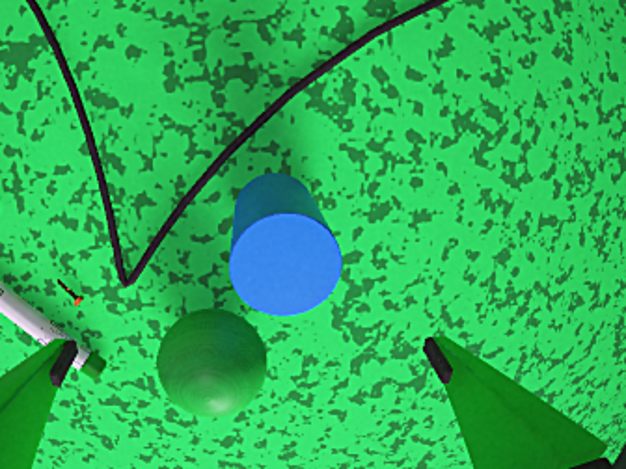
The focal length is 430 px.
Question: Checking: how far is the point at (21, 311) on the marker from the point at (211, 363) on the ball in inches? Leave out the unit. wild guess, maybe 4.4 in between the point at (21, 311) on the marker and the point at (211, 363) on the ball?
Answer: 4.8

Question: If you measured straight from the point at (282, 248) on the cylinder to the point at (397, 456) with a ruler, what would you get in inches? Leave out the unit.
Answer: 9

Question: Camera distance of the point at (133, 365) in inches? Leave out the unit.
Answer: 9.1

